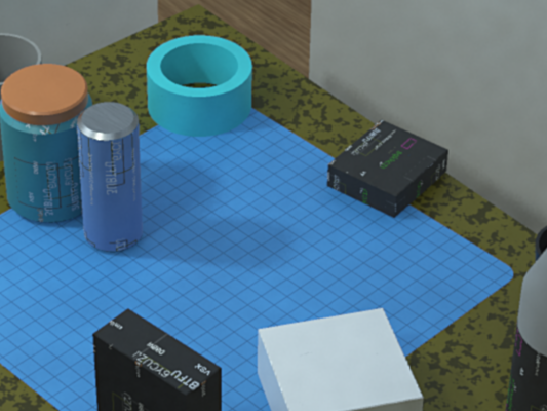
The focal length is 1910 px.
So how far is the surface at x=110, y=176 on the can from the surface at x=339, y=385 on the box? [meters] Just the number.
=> 0.29
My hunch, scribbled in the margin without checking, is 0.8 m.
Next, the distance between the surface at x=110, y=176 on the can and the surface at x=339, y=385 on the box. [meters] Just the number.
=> 0.29
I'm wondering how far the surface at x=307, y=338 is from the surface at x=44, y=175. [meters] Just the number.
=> 0.3
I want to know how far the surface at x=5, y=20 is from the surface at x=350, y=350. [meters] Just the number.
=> 0.63
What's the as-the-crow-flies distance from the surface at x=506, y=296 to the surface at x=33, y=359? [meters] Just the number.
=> 0.42
